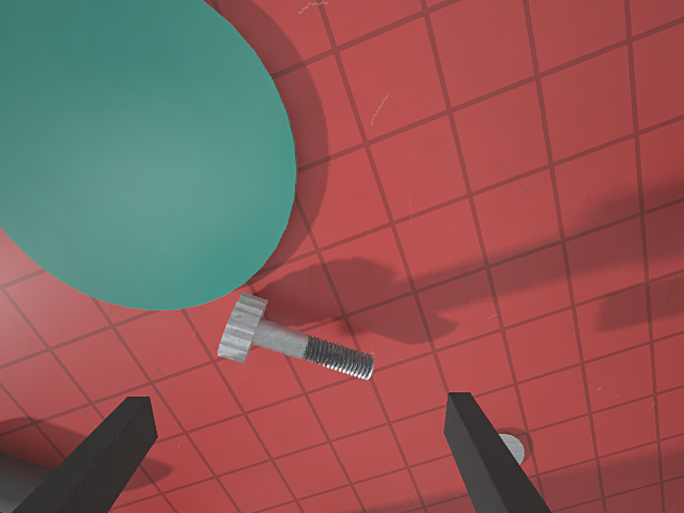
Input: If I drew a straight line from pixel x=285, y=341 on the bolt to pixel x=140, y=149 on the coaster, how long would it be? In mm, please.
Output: 65
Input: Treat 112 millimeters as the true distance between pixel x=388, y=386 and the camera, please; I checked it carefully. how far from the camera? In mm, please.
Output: 112
